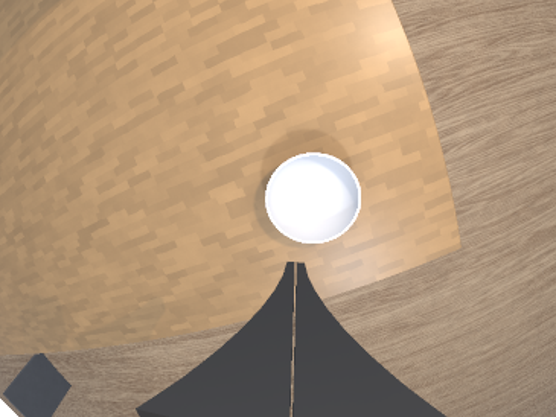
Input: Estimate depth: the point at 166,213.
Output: 0.427 meters.
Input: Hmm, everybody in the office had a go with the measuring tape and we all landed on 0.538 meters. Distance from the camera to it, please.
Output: 0.538 meters.
